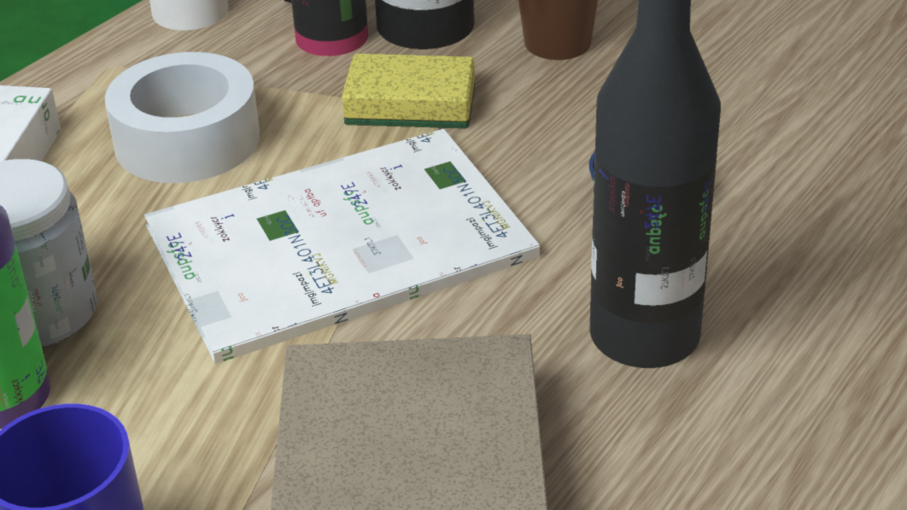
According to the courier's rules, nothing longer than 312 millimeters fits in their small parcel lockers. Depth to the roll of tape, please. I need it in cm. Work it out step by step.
Actual span ≈ 11.0 cm
Endpoints: (110, 127), (255, 107)
Span in pixels = √((255 - 110)² + (127 - 107)²) = 146 px
Focal length ≈ 1500 px
Depth = focal length · actual span / span in pixels = 1500 · 11.0 / 146 = 113.0 cm
